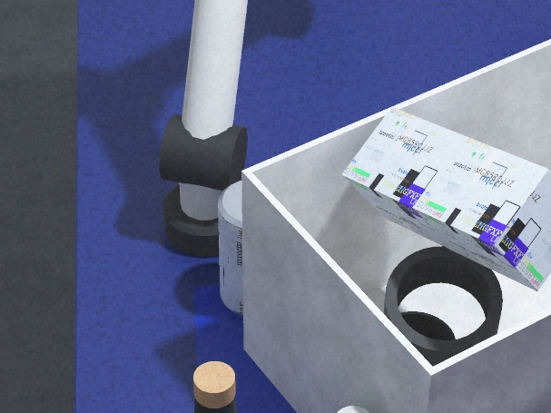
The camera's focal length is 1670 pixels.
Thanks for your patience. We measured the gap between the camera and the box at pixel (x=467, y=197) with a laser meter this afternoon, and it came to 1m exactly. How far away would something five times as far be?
5m

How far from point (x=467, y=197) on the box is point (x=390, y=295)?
0.09m

